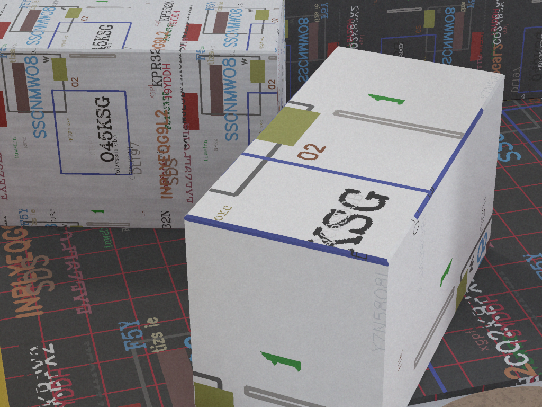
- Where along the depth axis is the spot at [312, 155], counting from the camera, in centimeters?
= 40
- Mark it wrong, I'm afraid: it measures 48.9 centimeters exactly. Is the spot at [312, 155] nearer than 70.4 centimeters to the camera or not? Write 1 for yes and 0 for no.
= 1
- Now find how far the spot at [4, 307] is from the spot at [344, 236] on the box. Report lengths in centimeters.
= 18.5
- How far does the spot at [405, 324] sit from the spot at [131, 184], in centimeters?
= 17.7
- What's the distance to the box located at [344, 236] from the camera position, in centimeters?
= 44.2
